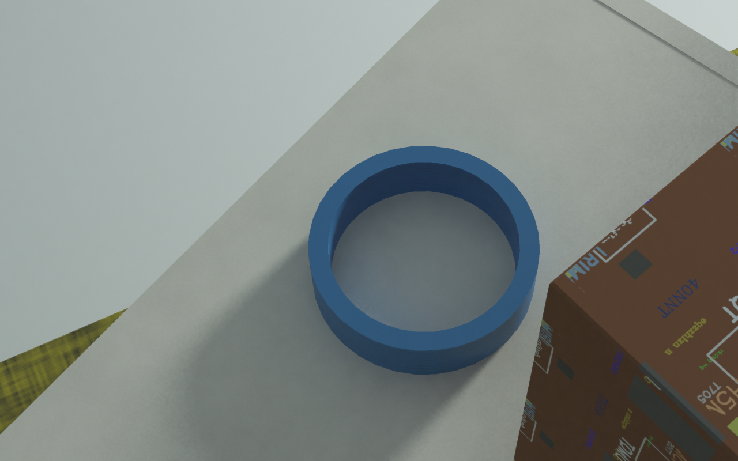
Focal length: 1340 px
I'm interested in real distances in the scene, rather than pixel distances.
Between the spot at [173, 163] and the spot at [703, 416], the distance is 1544 mm.
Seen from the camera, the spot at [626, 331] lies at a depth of 312 mm.
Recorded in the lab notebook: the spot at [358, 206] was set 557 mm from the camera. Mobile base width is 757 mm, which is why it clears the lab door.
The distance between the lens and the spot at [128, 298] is 1708 mm.
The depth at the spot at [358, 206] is 557 mm.
